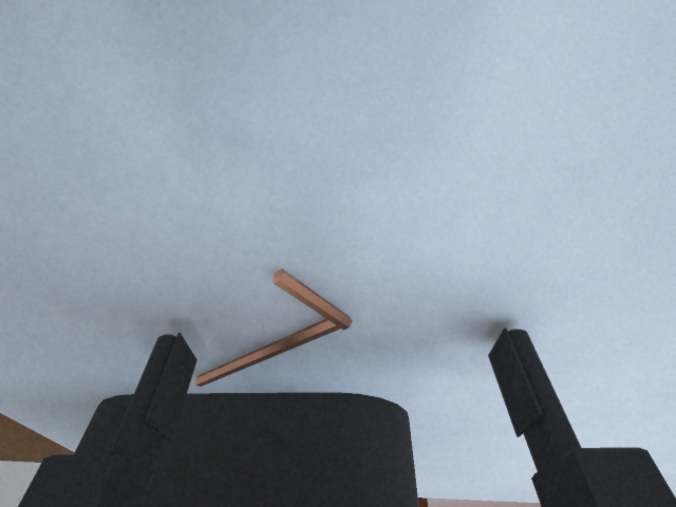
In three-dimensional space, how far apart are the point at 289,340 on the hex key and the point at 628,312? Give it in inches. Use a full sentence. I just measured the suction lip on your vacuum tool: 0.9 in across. The point at 289,340 on the hex key and the point at 628,312 are 4.5 in apart.
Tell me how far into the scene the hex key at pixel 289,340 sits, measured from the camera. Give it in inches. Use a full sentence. The distance between the lens and the hex key at pixel 289,340 is 4.8 in.
